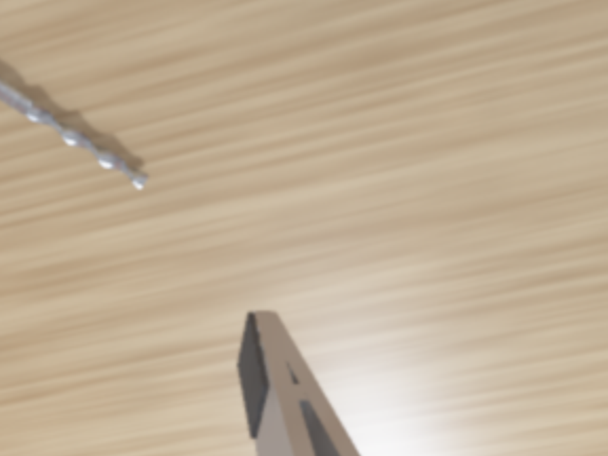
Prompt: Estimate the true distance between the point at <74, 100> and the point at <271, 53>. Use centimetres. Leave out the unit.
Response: 5

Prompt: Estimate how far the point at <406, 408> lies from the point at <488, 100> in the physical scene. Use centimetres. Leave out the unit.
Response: 12.8

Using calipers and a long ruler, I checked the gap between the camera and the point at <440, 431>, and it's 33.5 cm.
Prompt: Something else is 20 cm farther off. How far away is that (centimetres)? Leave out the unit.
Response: 53.5

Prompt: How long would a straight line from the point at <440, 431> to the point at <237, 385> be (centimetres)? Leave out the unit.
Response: 8.2

